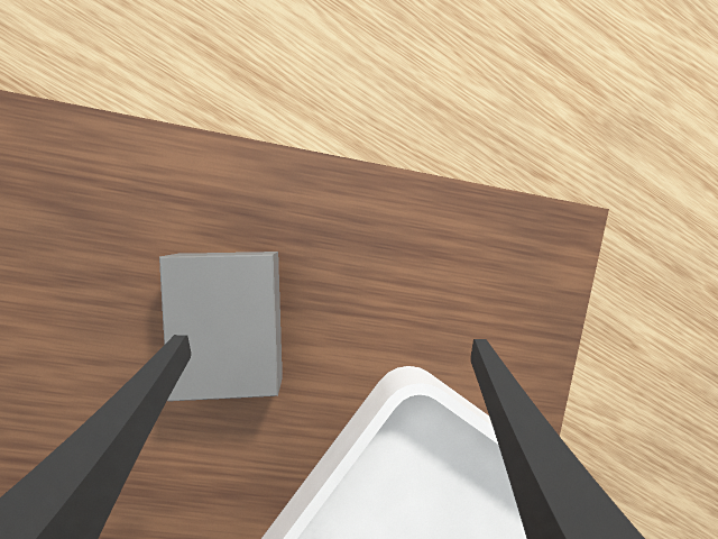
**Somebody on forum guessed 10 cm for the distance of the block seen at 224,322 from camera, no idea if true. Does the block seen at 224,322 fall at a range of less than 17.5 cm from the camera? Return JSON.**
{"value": false}

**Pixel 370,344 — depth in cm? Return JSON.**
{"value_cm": 26.9}

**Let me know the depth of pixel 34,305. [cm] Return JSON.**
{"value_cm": 24.8}

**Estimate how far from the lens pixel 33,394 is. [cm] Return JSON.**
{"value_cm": 25.3}

